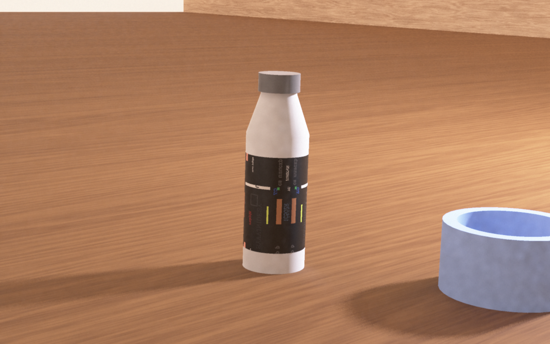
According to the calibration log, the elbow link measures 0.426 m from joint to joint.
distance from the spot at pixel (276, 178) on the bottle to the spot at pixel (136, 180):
0.356 m
